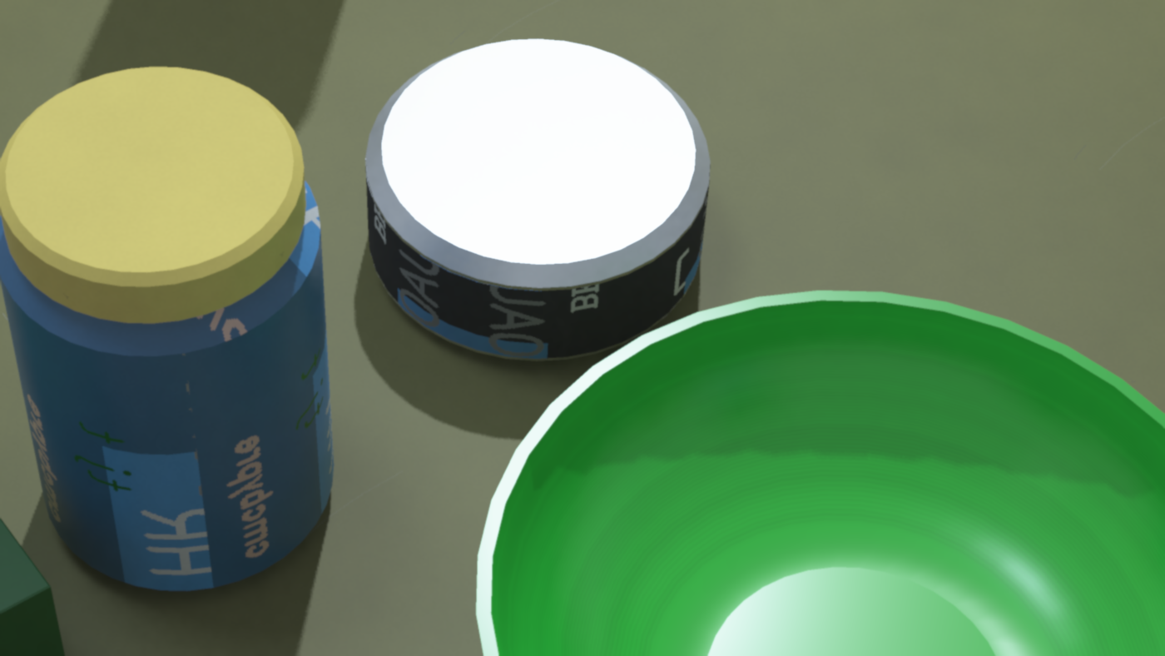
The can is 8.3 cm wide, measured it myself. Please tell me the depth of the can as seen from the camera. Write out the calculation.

True size = 8.3 cm (given)
Edge pixels: (366, 187), (705, 213)
Size in pixels = √((705 − 366)² + (213 − 187)²) = 340 px
Focal length ≈ 2570 px
Depth = focal length × true size / size in pixels = 2570 × 8.3 / 340 = 62.7 cm
